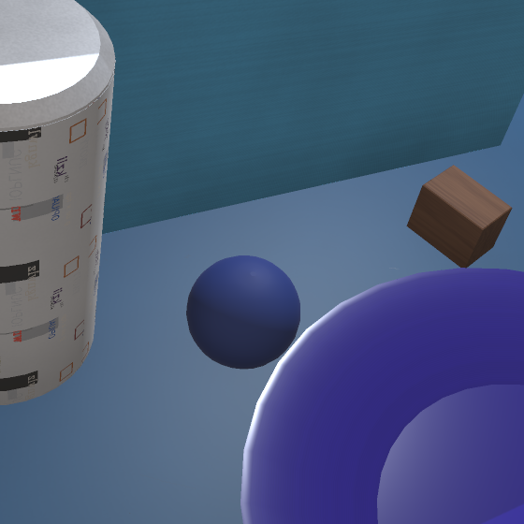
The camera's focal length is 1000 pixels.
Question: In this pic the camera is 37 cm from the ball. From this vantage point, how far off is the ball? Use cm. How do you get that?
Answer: Depth ≈ 37.0 cm (as stated)
Answer: 37.0 cm
